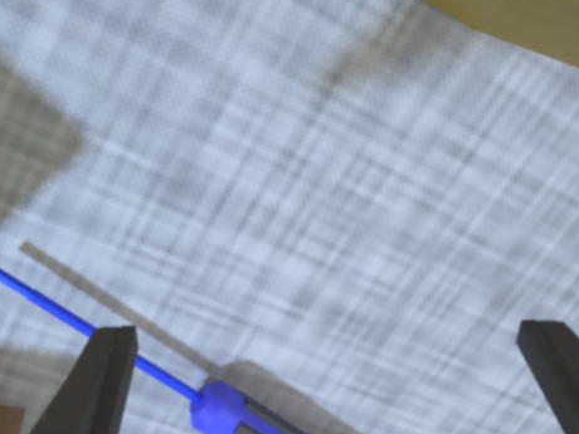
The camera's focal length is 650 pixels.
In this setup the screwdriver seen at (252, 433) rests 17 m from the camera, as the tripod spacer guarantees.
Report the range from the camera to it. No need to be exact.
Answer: That 17 m doesn't fit this picture. I'd estimate 17cm.
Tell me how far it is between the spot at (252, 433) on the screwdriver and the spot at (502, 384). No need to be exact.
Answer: I get 8cm.
